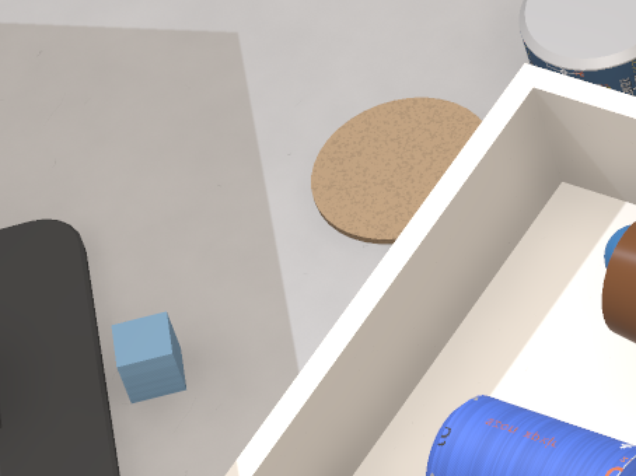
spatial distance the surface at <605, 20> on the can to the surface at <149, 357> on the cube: 30 cm.
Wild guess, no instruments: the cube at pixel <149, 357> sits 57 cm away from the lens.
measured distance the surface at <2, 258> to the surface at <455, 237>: 26 cm.
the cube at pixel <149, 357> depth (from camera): 301 cm.
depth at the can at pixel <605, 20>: 308 cm.
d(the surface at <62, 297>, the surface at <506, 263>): 23 cm.
